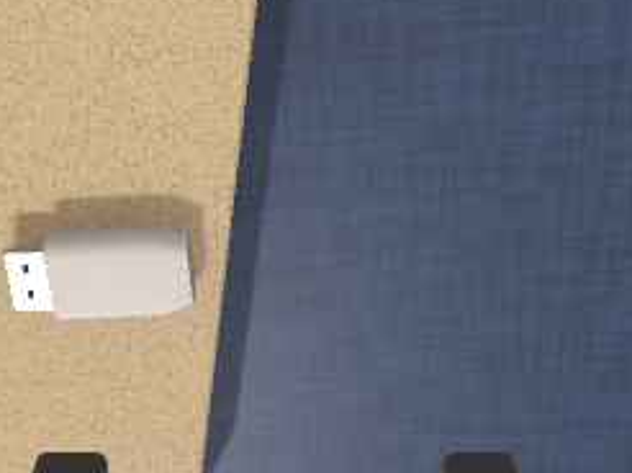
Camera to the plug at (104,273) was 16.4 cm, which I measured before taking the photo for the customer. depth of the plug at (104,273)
16.4 cm
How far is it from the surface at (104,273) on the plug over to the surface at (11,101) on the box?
3.3 cm
